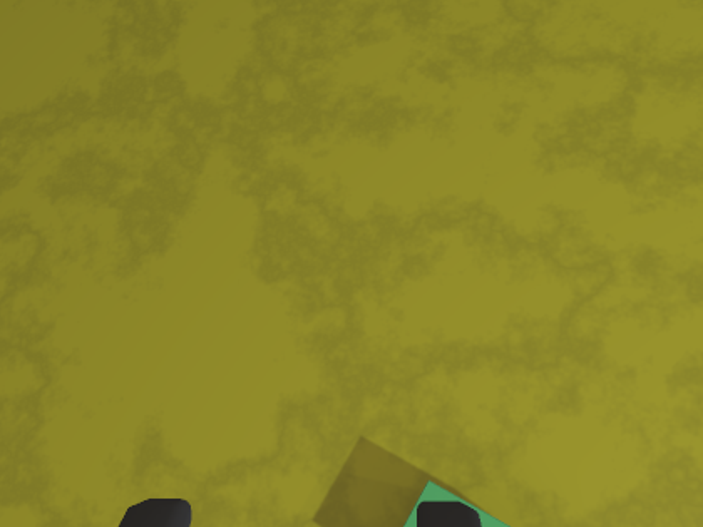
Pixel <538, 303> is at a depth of 46 centimetres.
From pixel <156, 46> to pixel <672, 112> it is 33 centimetres.
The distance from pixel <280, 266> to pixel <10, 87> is 25 centimetres.
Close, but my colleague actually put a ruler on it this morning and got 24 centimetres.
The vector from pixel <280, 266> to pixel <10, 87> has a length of 24 centimetres.
